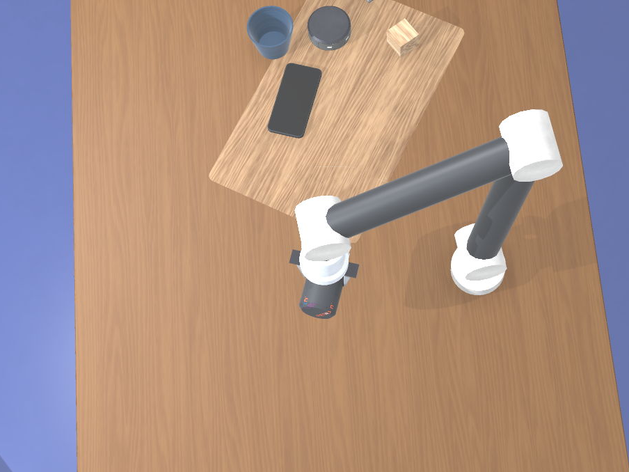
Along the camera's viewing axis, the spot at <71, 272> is 3.34 meters out.
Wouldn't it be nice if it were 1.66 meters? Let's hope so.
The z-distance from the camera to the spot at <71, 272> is 3.34 meters.
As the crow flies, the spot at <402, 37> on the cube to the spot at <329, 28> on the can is 0.15 meters.
